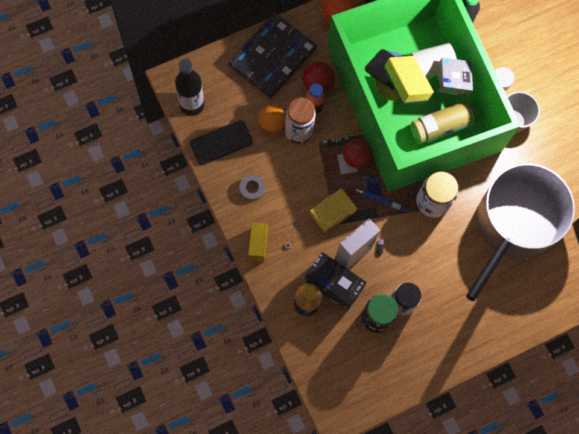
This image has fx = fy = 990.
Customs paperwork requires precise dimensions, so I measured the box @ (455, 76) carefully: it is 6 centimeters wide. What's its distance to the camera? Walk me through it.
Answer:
Actual size ~ 6.0 cm, as given
Endpoints: (438, 74), (471, 79)
Size in pixels = sqrt((471 - 438)**2 + (79 - 74)**2) = 33 px
Depth = focal length * actual size / size in pixels = 990 * 6.0 / 33 = 180.0 cm
